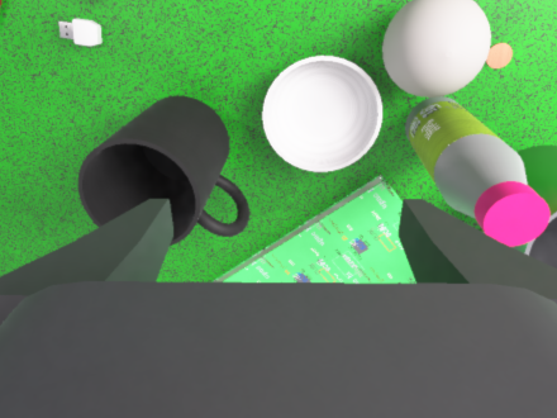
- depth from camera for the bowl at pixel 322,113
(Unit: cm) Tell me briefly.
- 32.6 cm from the camera.
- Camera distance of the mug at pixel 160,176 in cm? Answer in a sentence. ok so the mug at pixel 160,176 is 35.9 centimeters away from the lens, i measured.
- You said it's 35.9 cm.
